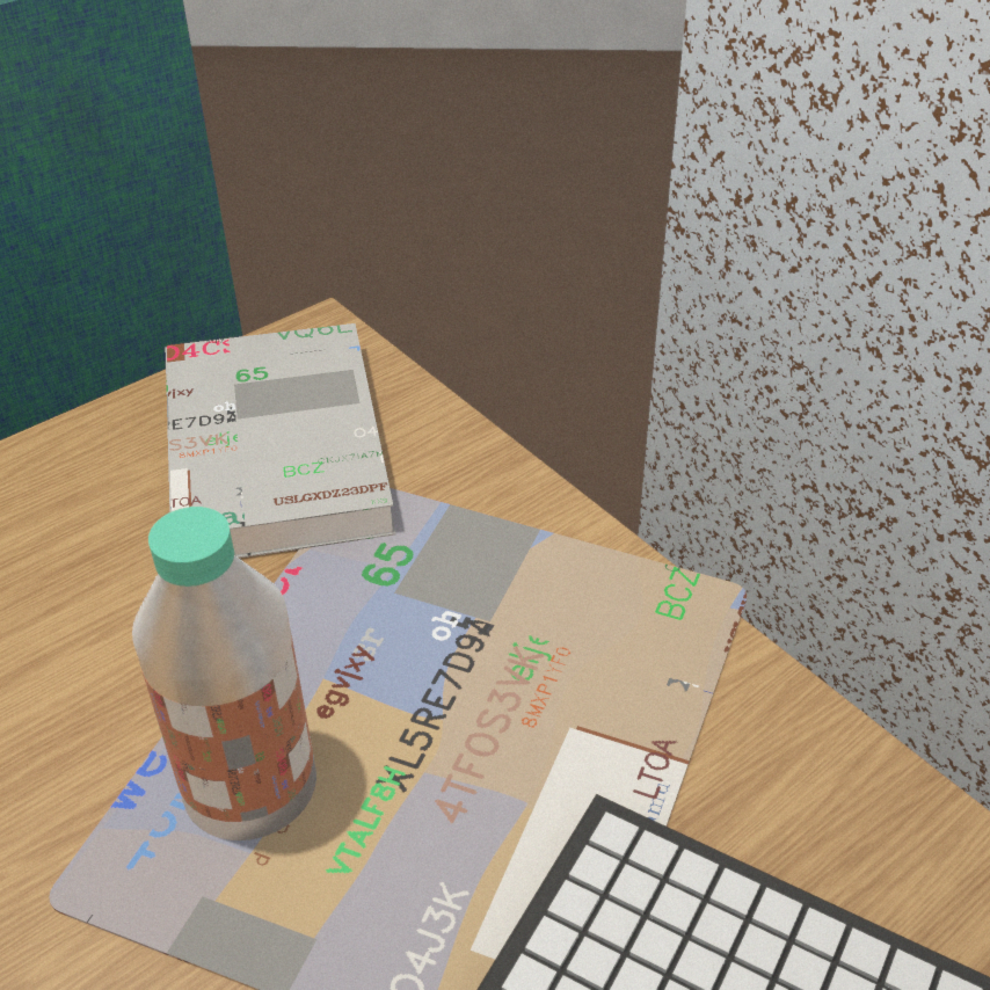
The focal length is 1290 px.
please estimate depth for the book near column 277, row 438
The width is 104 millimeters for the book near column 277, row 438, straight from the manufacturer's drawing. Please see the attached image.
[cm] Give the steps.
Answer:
Physical size = 10.4 cm (from the question)
Edges: (169, 455), (377, 431)
Size in the image = √((377 − 169)² + (455 − 431)²) = 209 px
Distance = focal length × physical size ÷ size in the image = 1290 × 10.4 ÷ 209 = 64.2 cm
